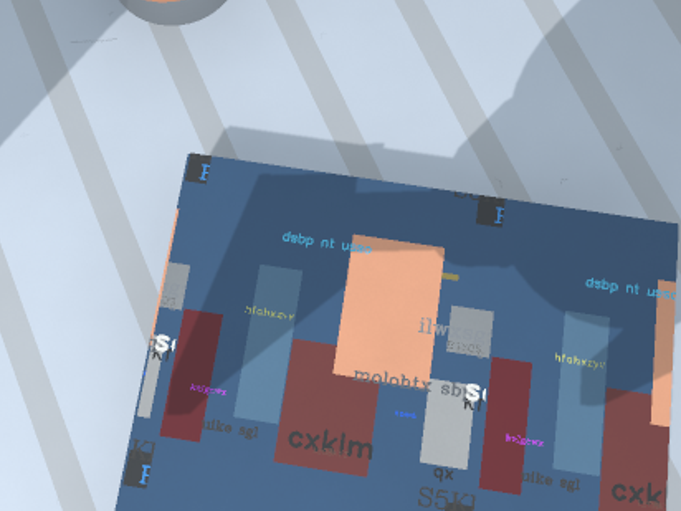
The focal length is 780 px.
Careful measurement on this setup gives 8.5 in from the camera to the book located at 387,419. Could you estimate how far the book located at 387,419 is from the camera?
8.5 in
